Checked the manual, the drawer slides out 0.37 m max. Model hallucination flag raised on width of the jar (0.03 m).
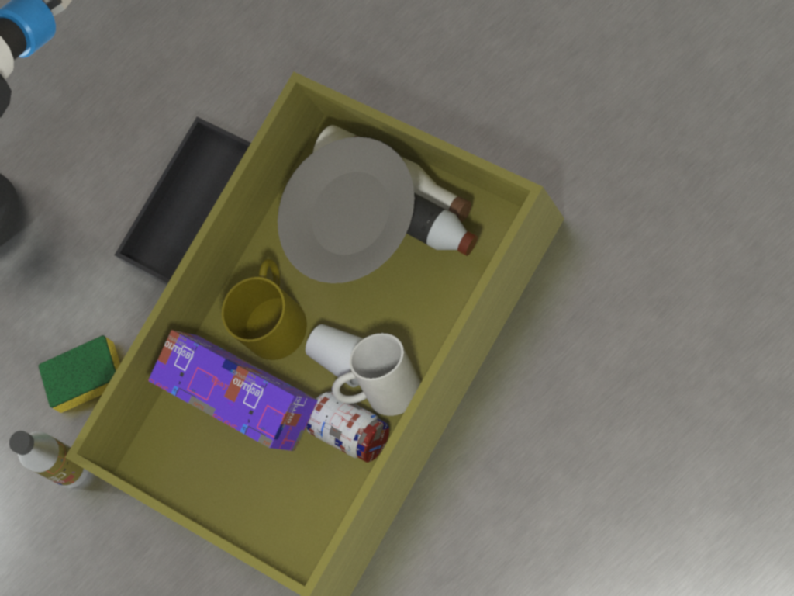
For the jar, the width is 0.06 m.
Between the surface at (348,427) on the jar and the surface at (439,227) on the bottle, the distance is 0.29 m.
